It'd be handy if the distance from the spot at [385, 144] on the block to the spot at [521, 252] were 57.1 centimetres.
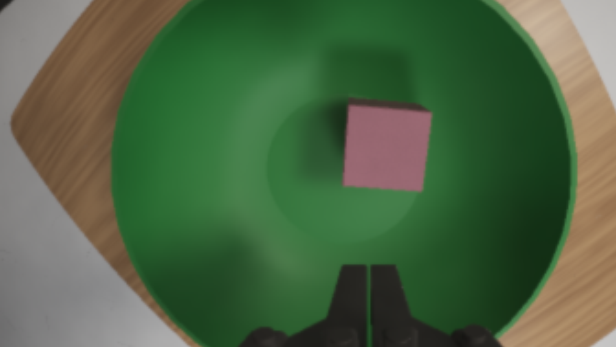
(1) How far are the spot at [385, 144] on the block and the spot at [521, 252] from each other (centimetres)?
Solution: 7.6 centimetres
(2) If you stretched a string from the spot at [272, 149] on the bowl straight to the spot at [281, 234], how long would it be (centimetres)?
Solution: 4.3 centimetres
